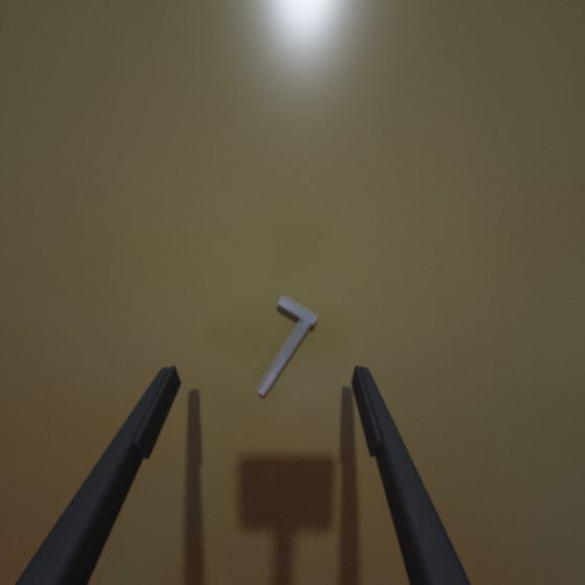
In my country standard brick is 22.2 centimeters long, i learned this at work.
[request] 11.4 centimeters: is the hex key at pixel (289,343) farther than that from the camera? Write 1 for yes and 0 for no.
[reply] 1
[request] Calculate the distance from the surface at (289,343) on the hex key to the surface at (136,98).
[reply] 15 centimeters
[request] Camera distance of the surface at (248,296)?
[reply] 14.1 centimeters
